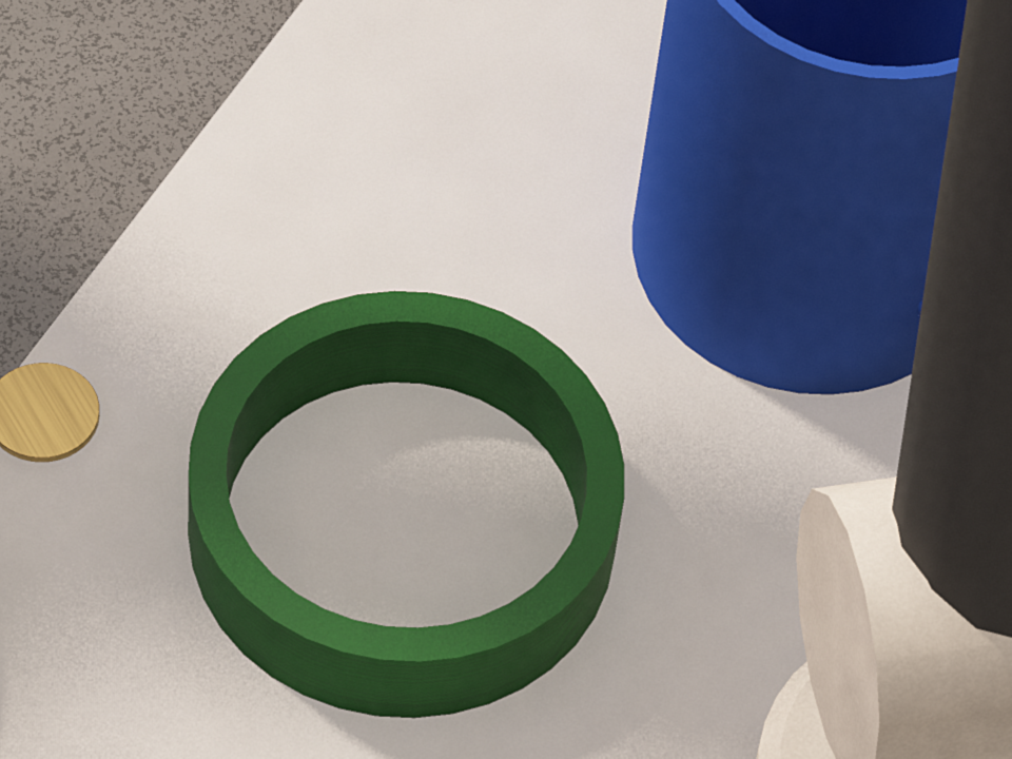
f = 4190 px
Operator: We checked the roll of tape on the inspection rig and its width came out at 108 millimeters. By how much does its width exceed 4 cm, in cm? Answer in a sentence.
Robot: Going by the figure you gave, it's 6.8 cm.
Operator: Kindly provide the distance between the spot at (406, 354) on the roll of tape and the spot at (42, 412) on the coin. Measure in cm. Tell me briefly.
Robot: 9.5 cm
